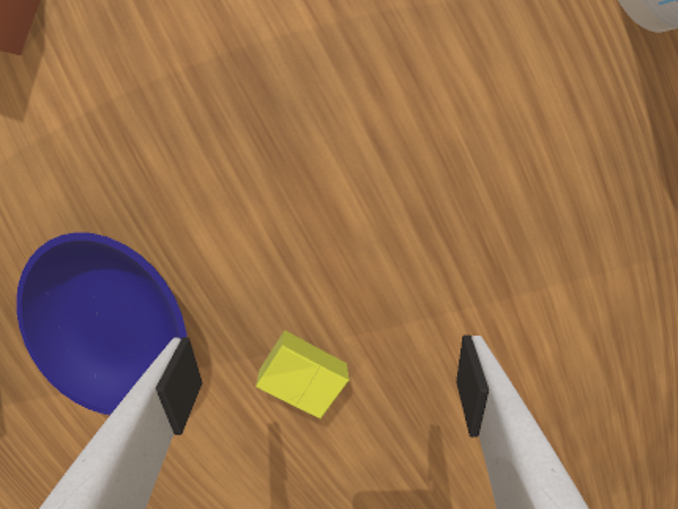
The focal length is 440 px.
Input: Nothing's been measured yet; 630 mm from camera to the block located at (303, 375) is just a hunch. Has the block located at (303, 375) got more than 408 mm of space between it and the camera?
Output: no
